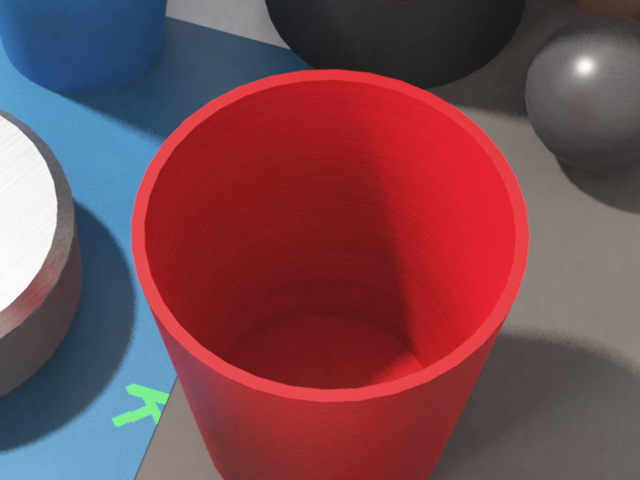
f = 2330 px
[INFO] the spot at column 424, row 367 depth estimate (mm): 601
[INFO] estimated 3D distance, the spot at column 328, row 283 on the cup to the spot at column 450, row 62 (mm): 85
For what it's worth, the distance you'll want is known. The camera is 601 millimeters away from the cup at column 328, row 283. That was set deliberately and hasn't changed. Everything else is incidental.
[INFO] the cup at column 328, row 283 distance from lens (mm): 601
